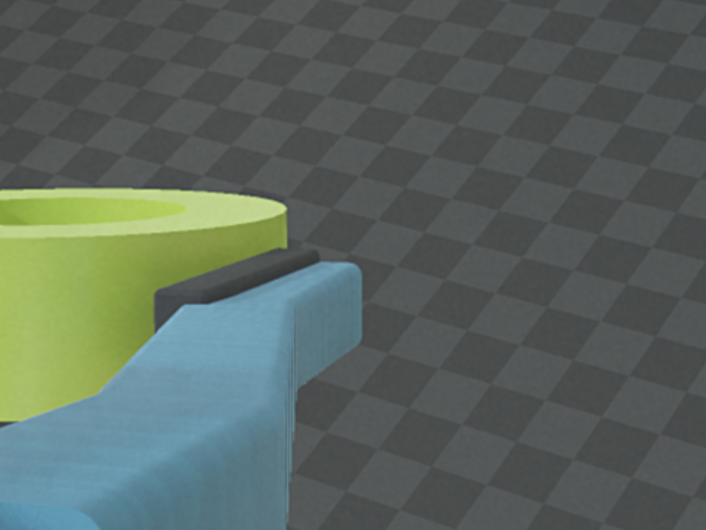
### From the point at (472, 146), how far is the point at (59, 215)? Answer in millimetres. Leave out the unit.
1672

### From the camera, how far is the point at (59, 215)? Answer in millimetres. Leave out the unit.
240

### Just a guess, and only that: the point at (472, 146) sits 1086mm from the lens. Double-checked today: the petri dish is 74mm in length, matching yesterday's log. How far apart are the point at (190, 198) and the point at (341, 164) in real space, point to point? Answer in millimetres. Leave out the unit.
1680

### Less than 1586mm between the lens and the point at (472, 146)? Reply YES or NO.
NO

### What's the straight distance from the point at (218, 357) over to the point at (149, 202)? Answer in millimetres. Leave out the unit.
88

